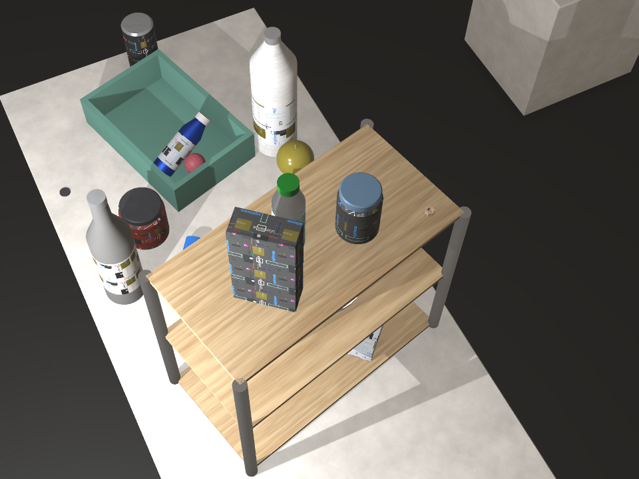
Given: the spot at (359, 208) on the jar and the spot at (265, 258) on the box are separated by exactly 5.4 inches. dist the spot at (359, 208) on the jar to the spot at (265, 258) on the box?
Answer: 5.4 inches
